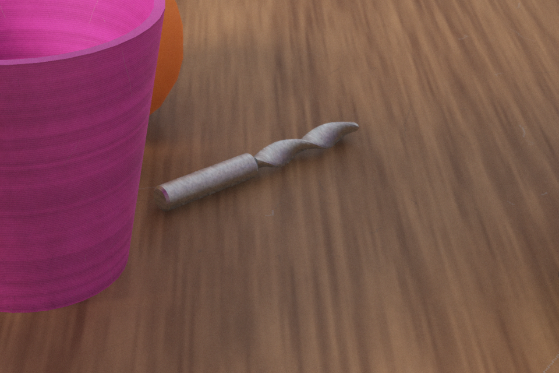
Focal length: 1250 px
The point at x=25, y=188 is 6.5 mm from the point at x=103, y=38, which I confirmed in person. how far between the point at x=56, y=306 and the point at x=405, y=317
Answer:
Close to 9.6 centimetres.
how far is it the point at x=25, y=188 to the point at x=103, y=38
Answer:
That 6.5 mm doesn't fit this picture. I'd estimate 6.5 centimetres.
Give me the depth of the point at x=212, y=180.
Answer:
Looks like 39.7 centimetres.
